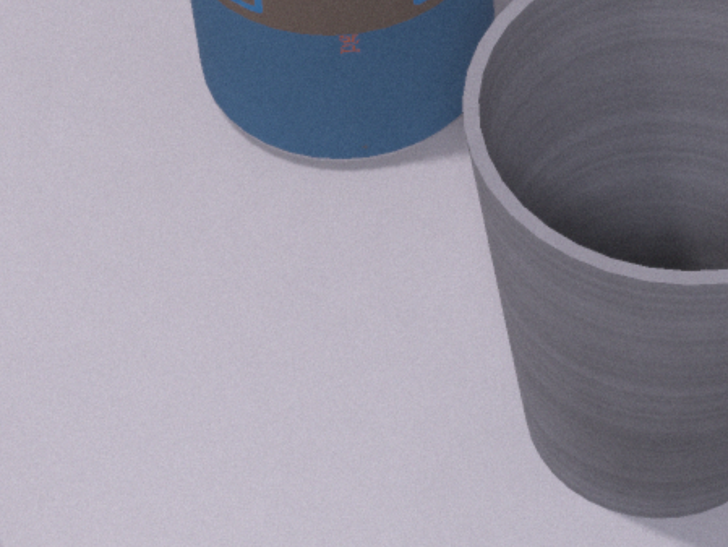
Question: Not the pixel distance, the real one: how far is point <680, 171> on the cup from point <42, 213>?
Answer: 159 mm

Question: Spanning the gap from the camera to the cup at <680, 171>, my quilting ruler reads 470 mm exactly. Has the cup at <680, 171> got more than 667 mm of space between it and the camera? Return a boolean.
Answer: false

